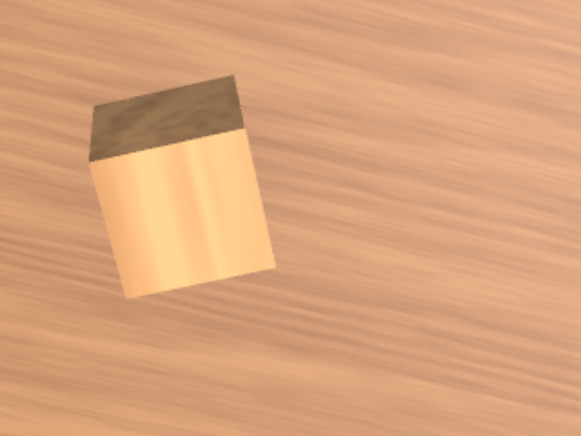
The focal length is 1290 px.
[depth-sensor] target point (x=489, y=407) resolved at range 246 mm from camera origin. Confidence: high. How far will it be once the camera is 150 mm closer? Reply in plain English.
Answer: Going by the figure you gave, it's 96 mm.
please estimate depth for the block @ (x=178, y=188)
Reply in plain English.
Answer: That's 194 mm.
